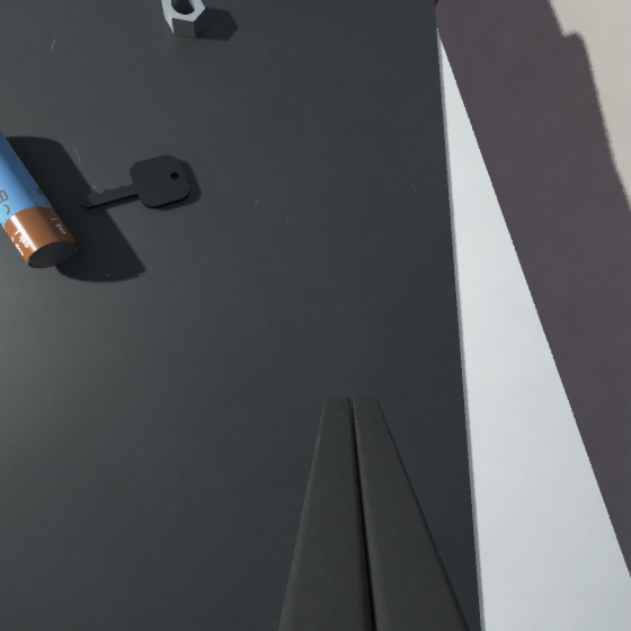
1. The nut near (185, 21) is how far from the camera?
That's 8.4 inches.
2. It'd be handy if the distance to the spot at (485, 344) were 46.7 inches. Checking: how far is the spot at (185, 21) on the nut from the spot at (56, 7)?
About 2.6 inches, straight-line.
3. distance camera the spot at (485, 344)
It's roughly 8.9 inches from the lens.
